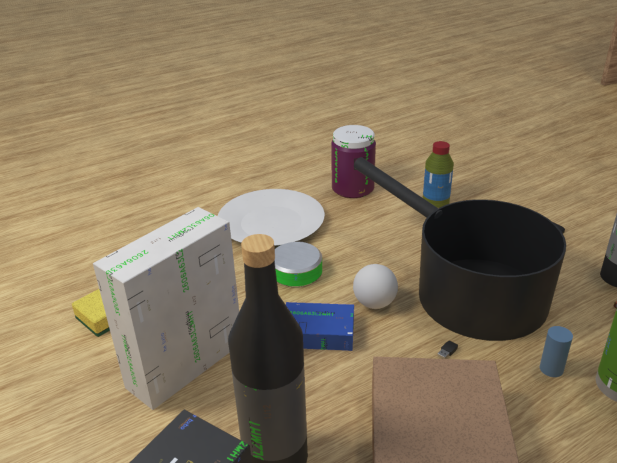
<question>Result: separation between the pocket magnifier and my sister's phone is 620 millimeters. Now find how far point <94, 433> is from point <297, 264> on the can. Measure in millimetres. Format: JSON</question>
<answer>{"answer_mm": 385}</answer>
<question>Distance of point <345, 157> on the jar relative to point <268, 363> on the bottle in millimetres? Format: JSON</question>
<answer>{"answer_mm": 641}</answer>
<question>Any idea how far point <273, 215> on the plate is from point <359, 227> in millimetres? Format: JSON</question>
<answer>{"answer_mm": 162}</answer>
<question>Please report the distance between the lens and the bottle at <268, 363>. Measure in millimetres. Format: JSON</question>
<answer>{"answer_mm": 619}</answer>
